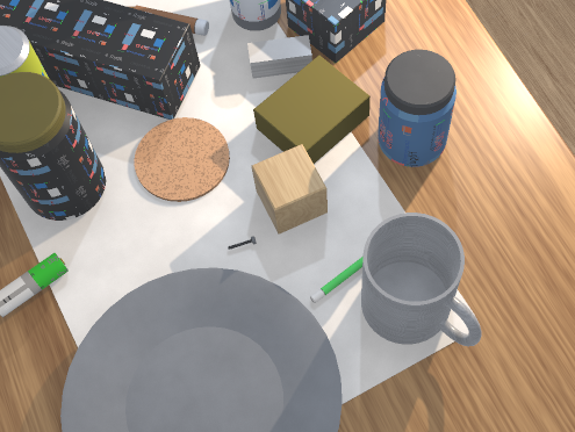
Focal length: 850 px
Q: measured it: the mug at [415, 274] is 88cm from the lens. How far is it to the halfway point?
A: 44cm
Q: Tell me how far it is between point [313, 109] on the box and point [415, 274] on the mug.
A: ~21.5cm
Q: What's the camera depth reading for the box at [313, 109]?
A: ~93.7cm
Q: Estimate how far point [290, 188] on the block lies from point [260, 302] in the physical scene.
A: ~12.1cm
